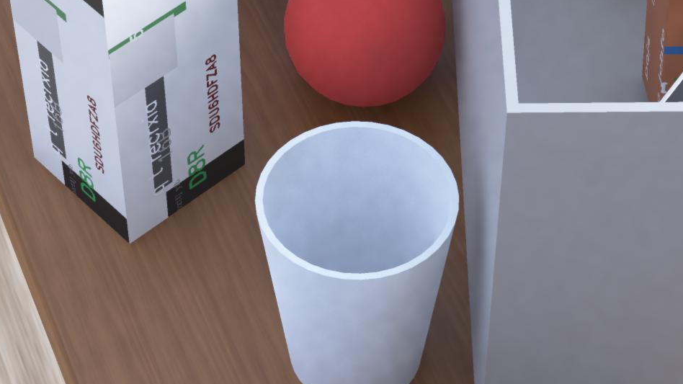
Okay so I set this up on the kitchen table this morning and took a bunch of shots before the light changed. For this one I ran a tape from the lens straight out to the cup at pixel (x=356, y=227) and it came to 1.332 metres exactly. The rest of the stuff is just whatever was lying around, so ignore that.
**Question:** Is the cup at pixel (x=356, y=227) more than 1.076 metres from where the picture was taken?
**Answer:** yes

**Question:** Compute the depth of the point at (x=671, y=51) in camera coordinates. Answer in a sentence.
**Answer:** The camera is 1.386 metres from the point at (x=671, y=51).

